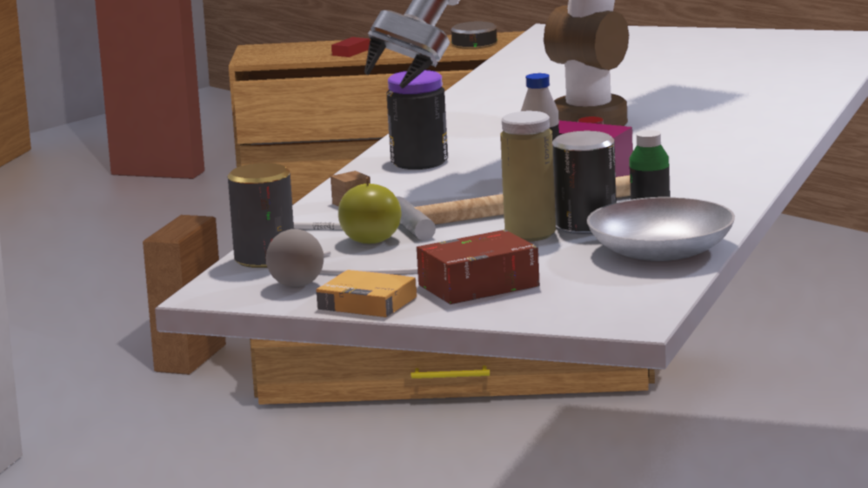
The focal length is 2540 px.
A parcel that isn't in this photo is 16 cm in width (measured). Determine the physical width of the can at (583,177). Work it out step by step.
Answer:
Distance ≈ 302.3 cm
Opposite edges: (554, 183), (615, 181)
Apparent size = √((615 − 554)² + (183 − 181)²) = 61 px
Physical size = distance × apparent size / focal length = 302.3 × 61 / 2540 = 7.3 cm
